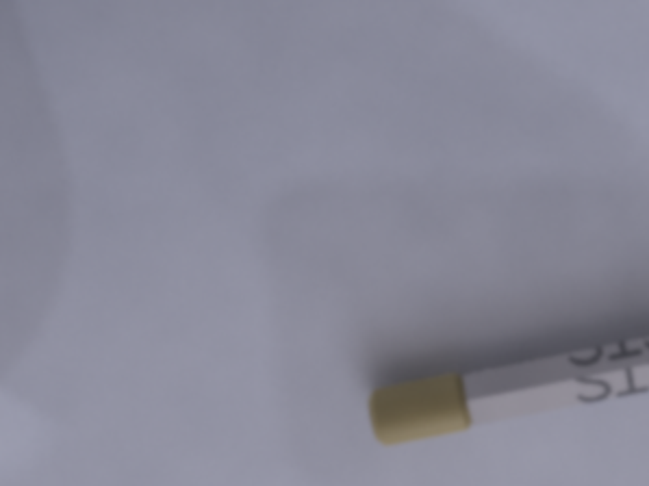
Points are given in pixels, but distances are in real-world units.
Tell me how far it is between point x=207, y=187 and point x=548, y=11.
49 millimetres.
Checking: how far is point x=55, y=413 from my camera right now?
160 millimetres.
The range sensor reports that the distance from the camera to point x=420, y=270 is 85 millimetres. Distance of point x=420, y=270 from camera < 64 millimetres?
No.
